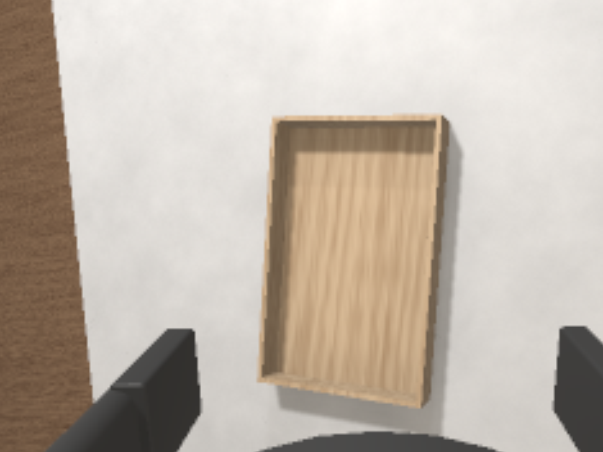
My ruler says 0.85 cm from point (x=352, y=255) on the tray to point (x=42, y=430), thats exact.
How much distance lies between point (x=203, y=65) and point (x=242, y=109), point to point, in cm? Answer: Roughly 6 cm.
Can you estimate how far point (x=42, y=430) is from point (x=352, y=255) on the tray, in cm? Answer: About 167.9 cm, going by the photo. Is 0.85 cm a typo?
